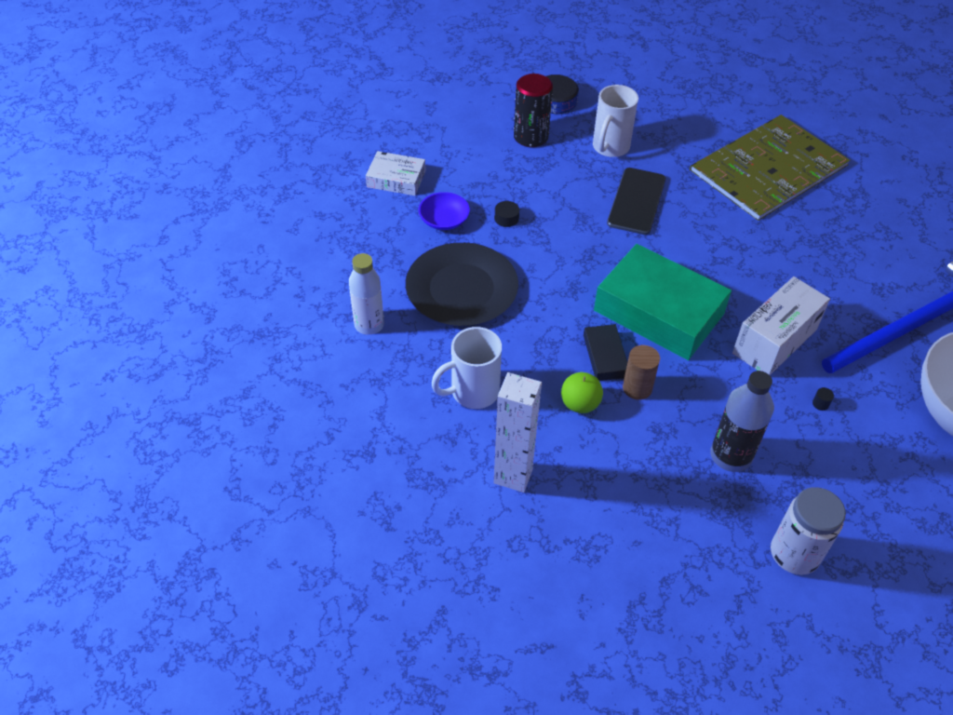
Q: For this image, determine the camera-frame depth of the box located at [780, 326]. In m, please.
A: That's 1.48 m.
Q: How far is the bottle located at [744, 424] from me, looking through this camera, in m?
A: Looks like 1.32 m.
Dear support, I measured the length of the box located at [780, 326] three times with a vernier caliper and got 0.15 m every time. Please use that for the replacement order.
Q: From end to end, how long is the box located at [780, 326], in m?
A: It's 0.15 m, as stated.
